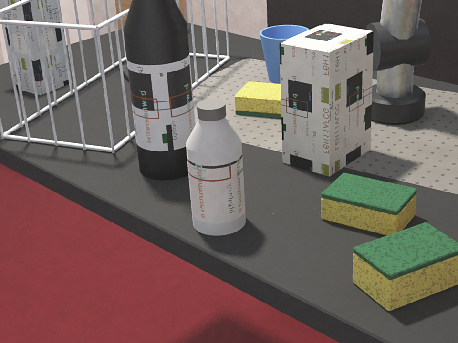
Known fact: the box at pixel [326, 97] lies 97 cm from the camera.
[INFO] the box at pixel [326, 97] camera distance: 97 cm
